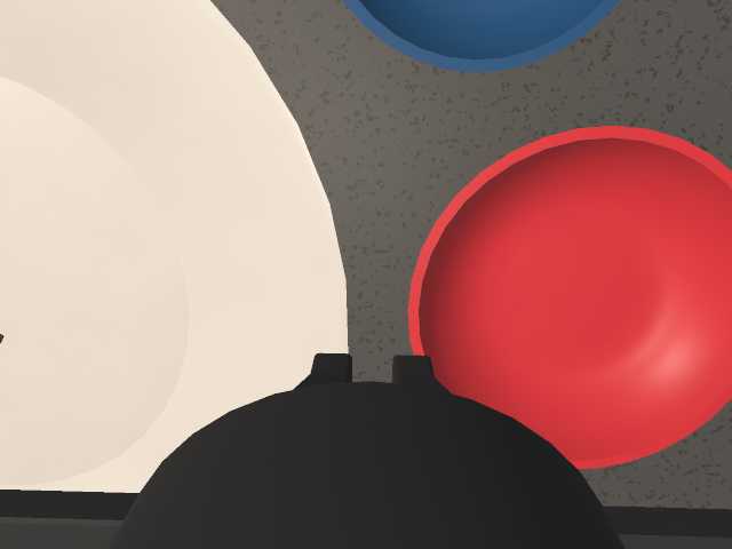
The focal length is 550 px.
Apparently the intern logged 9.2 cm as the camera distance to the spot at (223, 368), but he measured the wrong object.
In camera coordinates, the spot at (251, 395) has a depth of 17.4 cm.
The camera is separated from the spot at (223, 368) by 17.7 cm.
